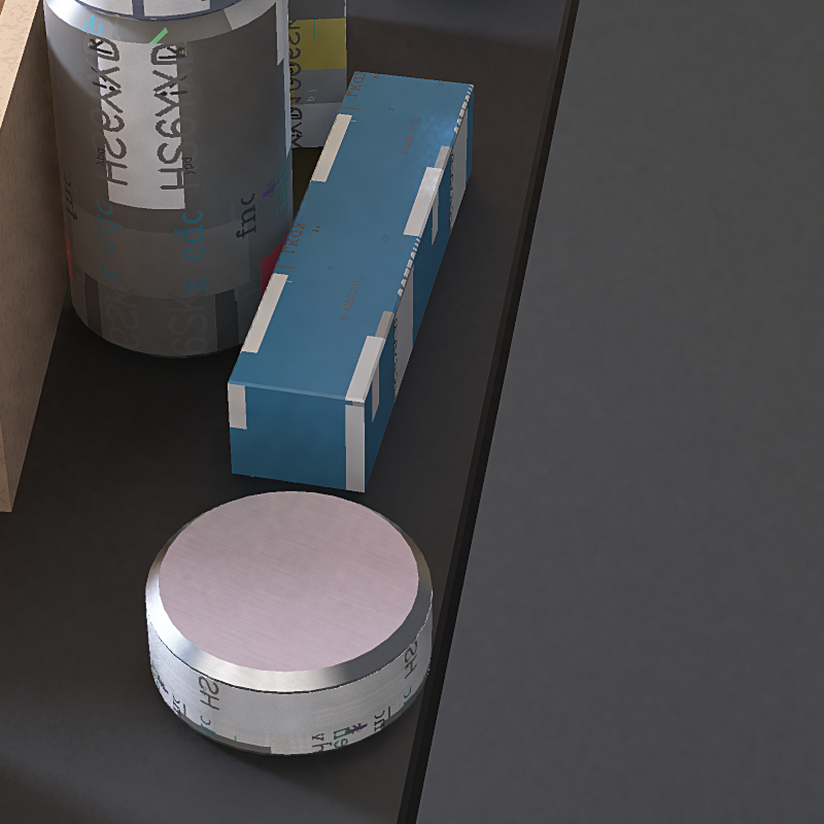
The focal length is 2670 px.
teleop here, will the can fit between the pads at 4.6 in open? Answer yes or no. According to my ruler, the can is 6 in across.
No
